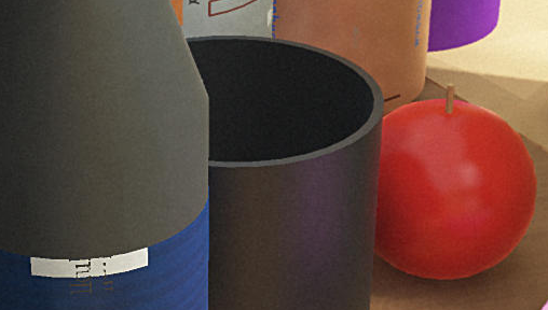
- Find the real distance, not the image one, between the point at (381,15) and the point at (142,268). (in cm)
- approximately 30 centimetres
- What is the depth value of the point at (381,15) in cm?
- approximately 60.7 centimetres
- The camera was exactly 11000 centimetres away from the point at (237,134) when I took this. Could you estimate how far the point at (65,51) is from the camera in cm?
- approximately 30.6 centimetres
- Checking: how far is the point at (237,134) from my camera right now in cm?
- About 51.5 centimetres, going by the photo. Is 11000 centimetres a typo?
